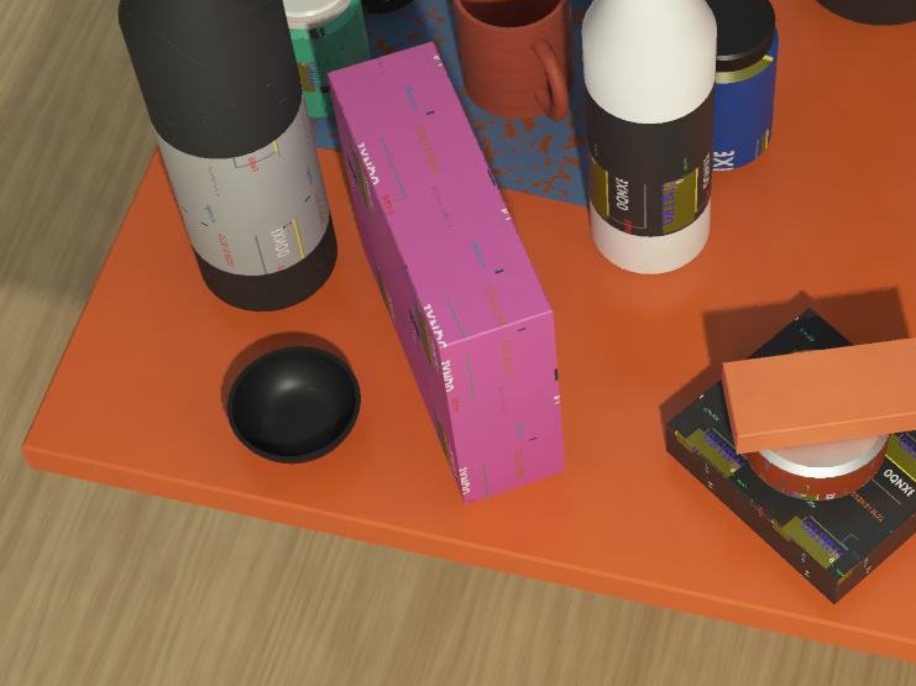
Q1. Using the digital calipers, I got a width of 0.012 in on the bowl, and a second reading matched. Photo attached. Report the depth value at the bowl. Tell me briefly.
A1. It's roughly 50.7 in from the lens.

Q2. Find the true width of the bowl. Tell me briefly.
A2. About 3.1 in, going by the photo. Is 0.012 in a typo?

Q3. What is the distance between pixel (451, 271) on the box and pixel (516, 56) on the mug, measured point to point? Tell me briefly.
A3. That's roughly 10.4 in.

